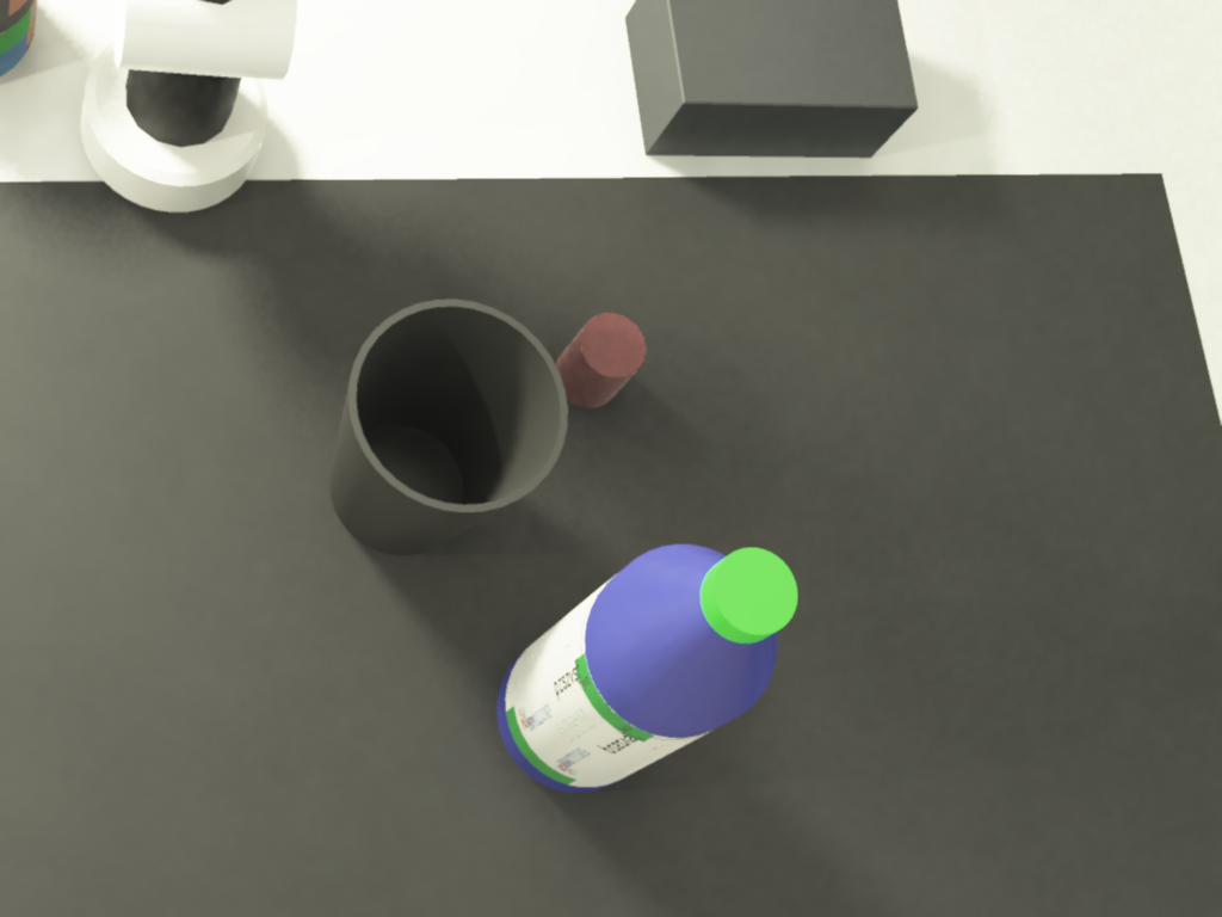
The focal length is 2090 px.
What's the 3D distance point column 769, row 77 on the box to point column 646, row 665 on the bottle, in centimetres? 33.9
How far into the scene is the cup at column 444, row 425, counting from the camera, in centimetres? 89.9
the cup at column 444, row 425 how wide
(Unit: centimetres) 8.5
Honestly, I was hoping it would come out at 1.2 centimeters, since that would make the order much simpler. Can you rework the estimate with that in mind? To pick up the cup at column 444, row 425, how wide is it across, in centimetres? 8.5
